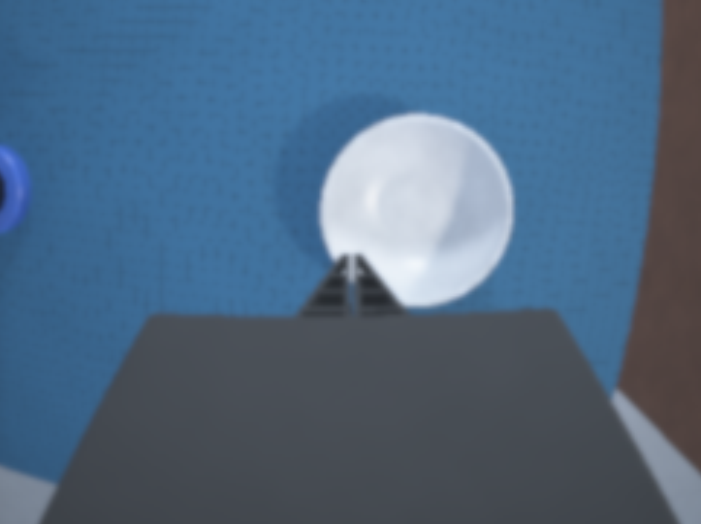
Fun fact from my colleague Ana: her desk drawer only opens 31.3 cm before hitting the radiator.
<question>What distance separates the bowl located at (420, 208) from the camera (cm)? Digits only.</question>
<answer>45.7</answer>
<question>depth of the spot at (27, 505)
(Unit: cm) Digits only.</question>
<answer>156.5</answer>
